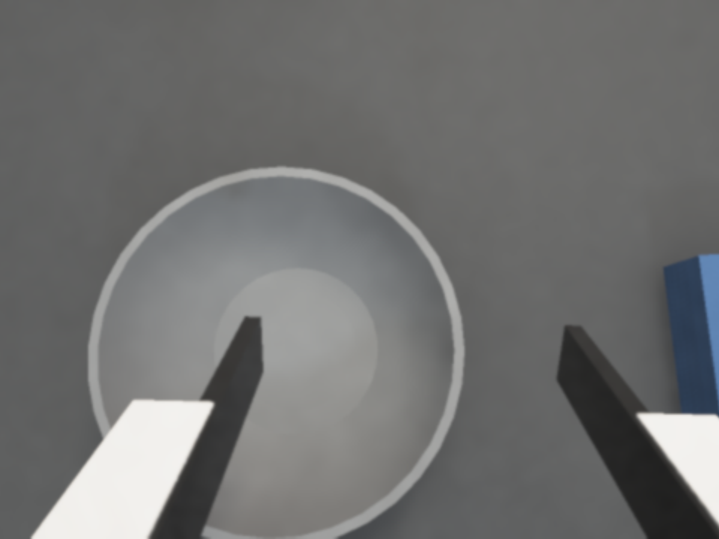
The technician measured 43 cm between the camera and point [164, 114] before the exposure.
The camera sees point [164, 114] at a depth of 43 cm.
